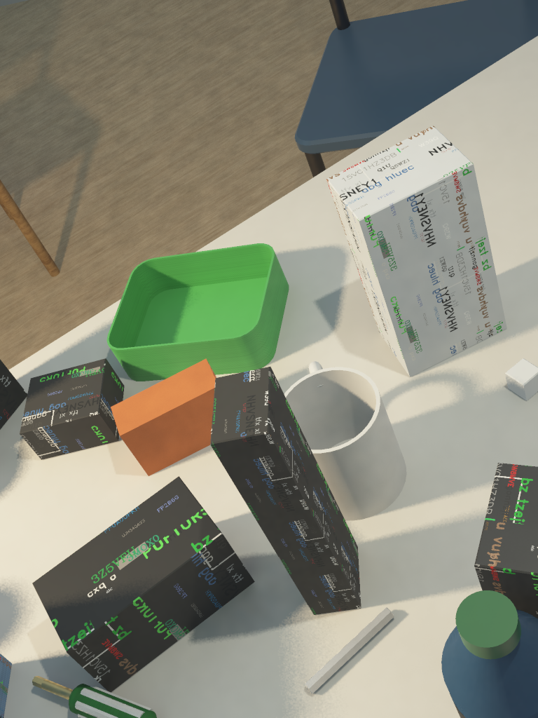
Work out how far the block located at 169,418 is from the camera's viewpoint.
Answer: Around 775 millimeters.
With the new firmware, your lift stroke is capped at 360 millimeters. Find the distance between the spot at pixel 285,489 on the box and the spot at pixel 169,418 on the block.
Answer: 241 millimeters or so.
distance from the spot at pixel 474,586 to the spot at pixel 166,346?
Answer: Around 356 millimeters, point to point.
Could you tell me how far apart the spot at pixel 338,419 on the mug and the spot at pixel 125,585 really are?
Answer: That's roughly 212 millimeters.
